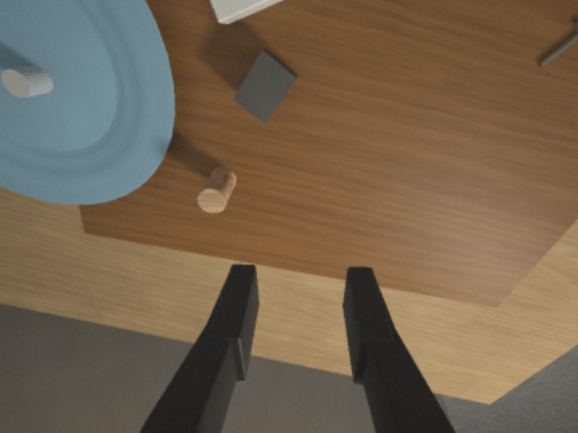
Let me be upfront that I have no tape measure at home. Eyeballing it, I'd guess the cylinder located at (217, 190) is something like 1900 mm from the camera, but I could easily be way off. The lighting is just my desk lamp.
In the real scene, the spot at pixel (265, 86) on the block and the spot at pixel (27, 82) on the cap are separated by 180 mm, point to point.
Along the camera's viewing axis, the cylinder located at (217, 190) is 242 mm out.
